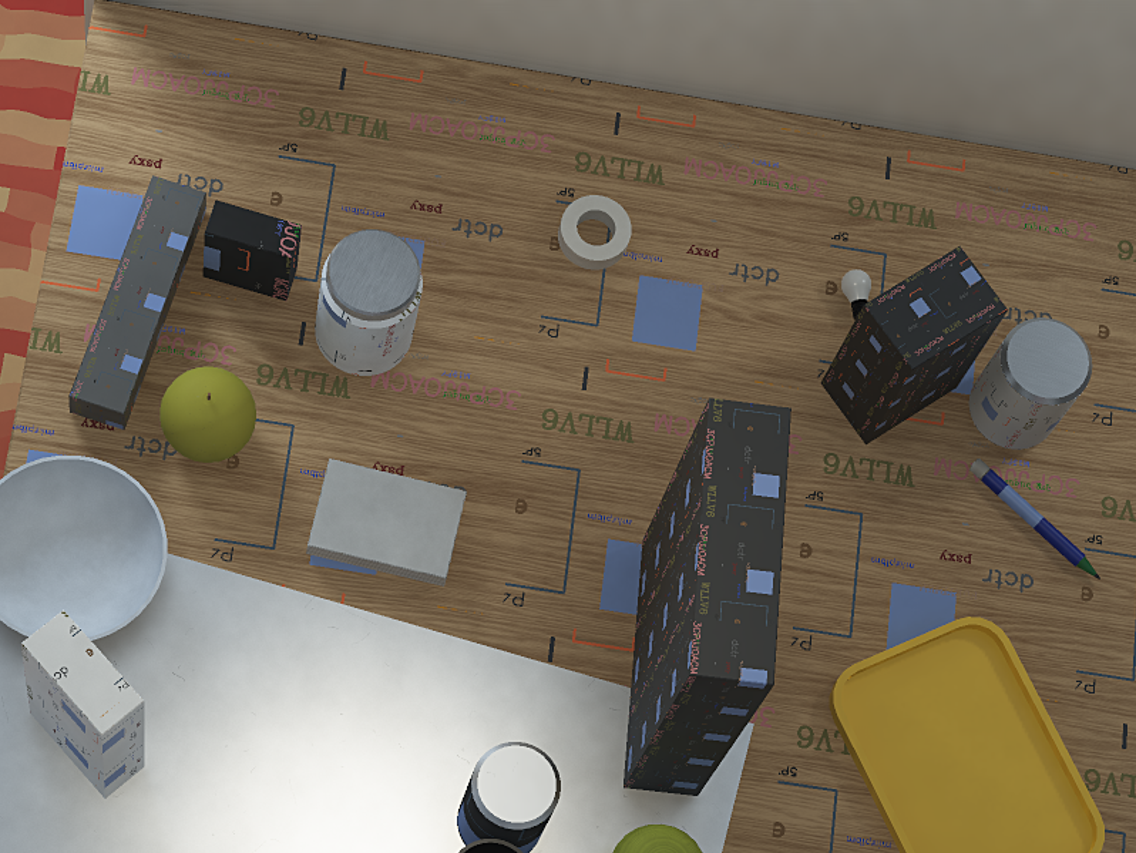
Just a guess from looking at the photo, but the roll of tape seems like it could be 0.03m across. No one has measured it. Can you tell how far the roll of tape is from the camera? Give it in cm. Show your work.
True size ≈ 5.7 cm
Endpoints: (561, 221), (627, 243)
Size in the image = √((627 - 561)² + (243 - 221)²) = 70 px
Focal length ≈ 3120 px
Depth = focal length × true size / size in the image = 3120 × 5.7 / 70 = 254.1 cm
